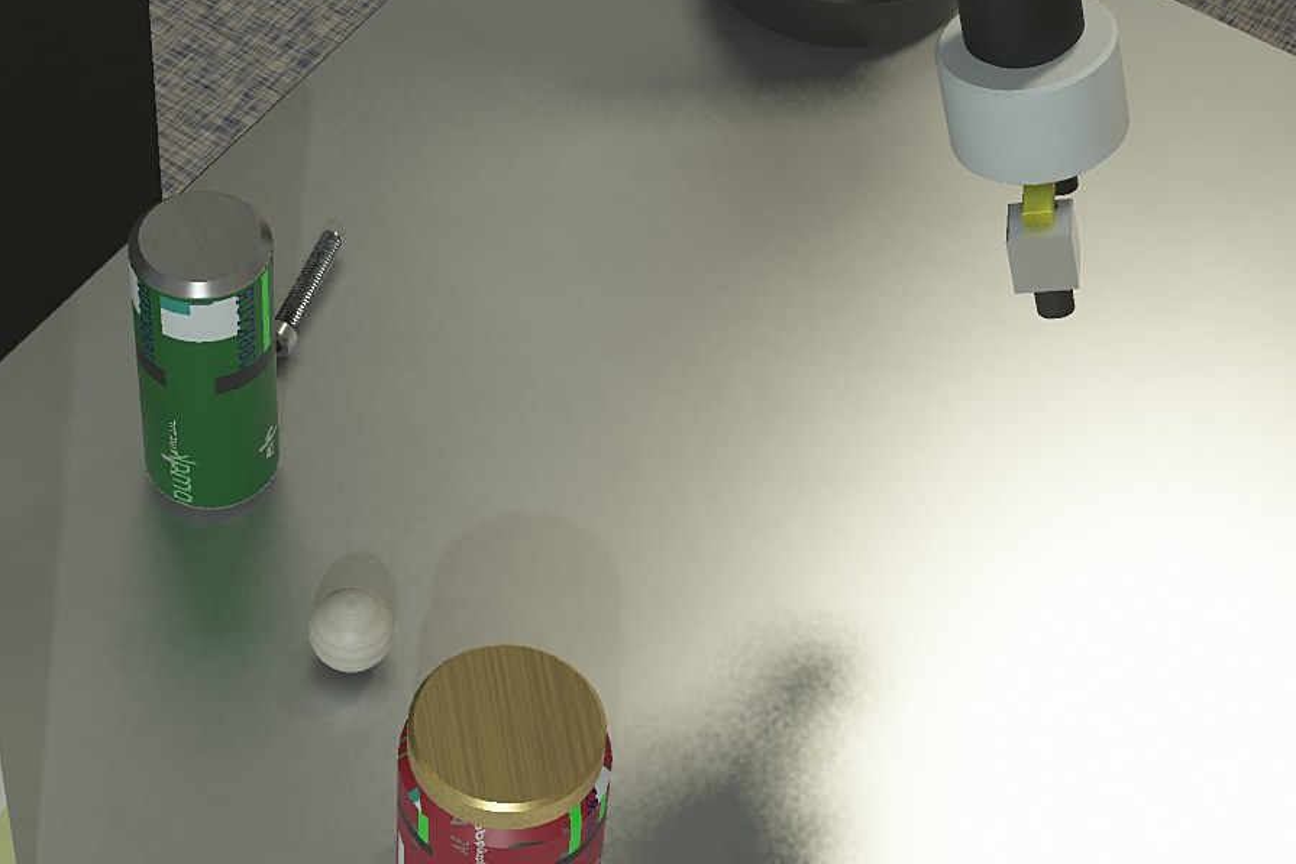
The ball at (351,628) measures 0.031 m across.
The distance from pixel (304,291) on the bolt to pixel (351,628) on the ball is 0.185 m.
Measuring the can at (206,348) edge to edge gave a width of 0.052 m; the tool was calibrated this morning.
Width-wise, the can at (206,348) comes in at 0.052 m.
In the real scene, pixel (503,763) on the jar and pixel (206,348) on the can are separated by 0.207 m, point to point.
